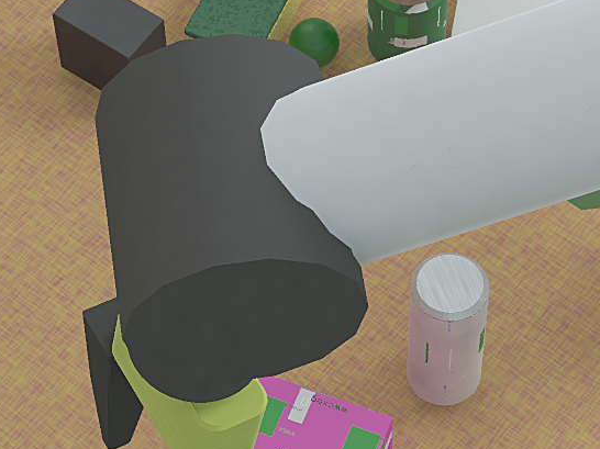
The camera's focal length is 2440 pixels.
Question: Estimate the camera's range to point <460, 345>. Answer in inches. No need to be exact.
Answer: Roughly 66 inches.

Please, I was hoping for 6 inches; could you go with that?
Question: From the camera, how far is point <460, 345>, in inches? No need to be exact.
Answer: Estimated at 66 inches.

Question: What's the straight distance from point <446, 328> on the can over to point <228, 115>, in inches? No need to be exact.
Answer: Just about 25 inches.

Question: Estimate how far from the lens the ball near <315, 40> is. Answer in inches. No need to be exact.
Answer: Approximately 74 inches.

